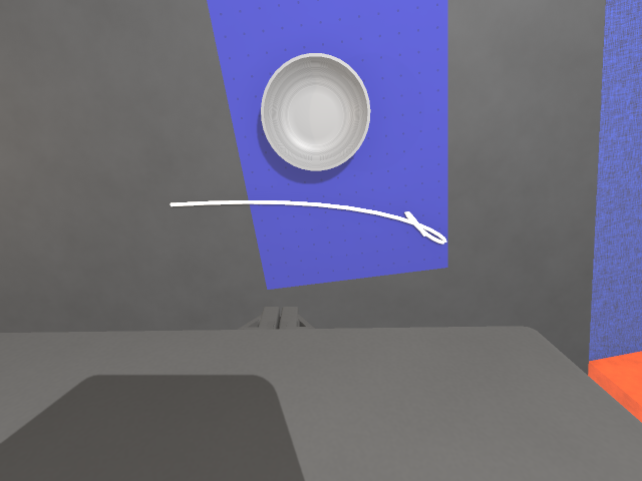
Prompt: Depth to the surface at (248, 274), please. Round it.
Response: 0.42 m

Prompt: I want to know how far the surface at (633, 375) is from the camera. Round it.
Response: 1.25 m

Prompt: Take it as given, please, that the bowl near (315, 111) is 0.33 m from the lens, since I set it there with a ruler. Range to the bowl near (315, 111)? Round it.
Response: 0.33 m

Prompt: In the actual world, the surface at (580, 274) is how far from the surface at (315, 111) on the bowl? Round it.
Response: 0.39 m

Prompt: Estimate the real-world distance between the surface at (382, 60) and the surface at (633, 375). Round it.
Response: 1.58 m

